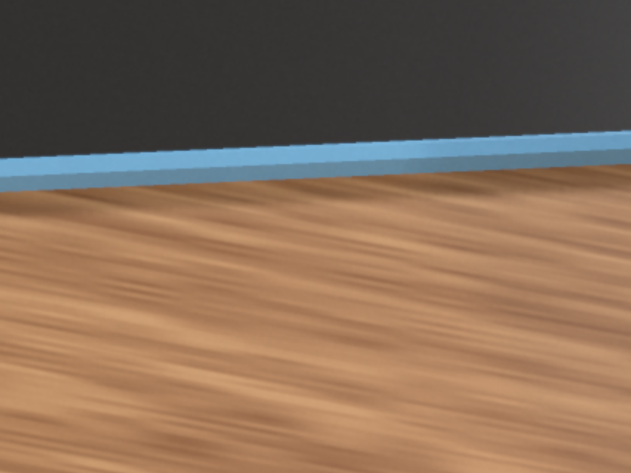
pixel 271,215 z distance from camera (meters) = 0.86
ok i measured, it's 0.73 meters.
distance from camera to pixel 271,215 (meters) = 0.73
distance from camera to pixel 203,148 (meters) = 0.73
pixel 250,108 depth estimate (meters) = 0.73
